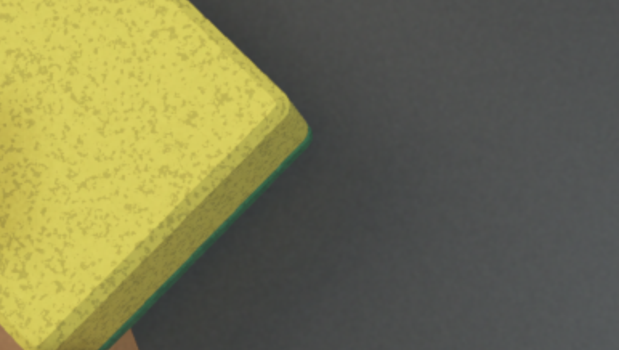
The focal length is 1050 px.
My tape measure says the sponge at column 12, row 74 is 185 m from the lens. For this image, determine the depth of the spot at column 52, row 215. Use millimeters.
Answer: 180 mm
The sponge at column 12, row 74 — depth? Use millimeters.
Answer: 185 m can't be right. It looks like about 185 mm.
